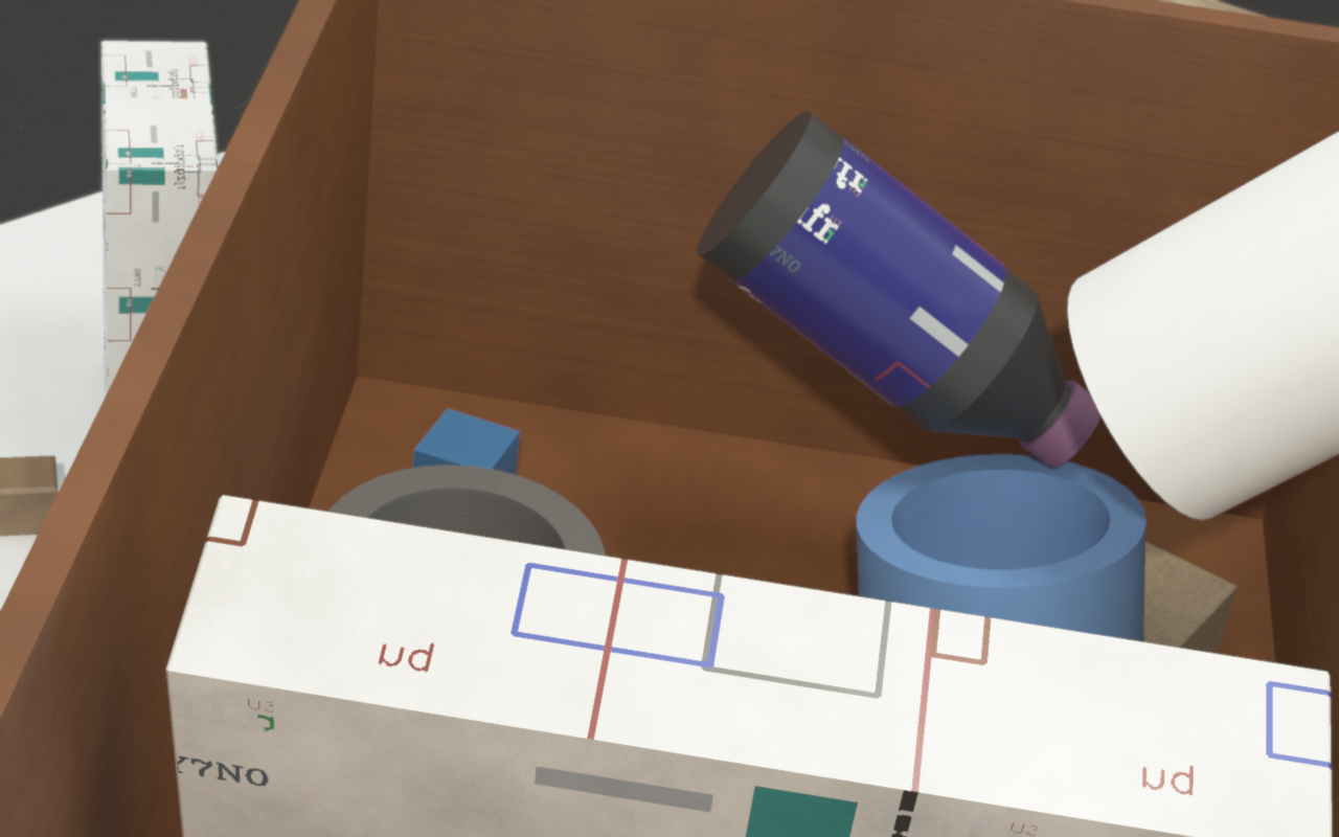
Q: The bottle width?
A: 63 mm.
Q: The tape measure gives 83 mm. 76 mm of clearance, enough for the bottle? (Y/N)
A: N.
